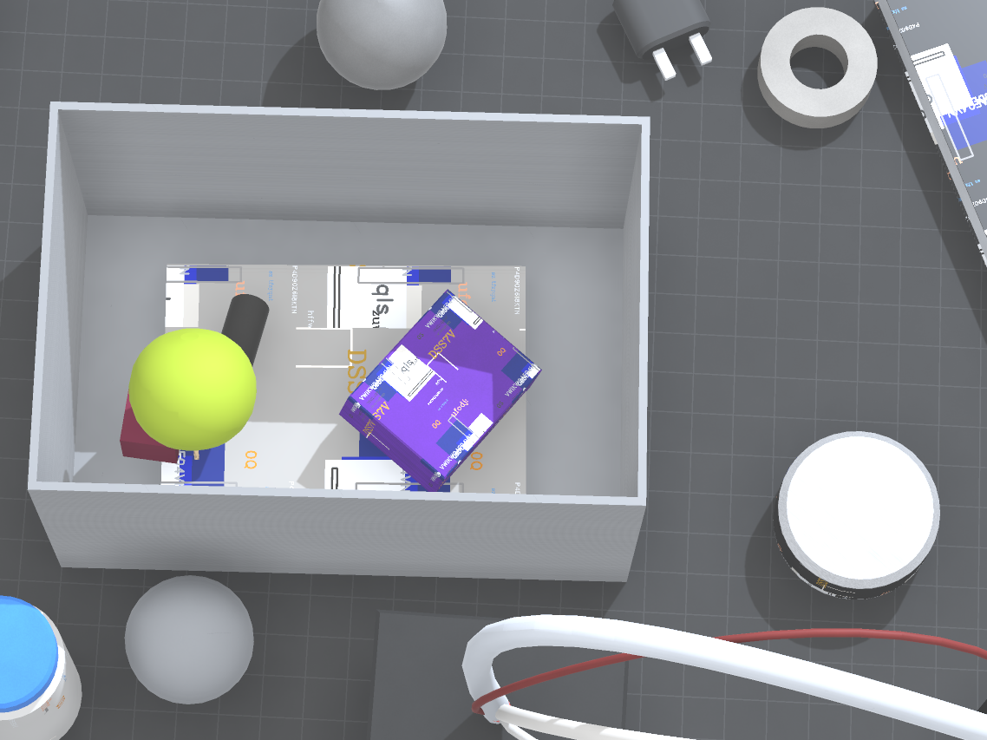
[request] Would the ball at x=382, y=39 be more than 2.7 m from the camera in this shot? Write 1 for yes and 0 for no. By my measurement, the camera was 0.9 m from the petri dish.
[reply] 0
